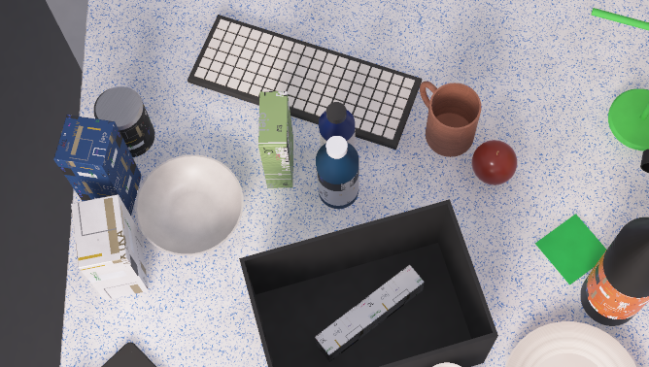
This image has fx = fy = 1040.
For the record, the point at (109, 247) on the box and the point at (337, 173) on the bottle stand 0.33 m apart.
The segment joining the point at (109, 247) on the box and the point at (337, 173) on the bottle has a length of 0.33 m.
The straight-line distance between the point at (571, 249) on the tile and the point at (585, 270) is 0.04 m.
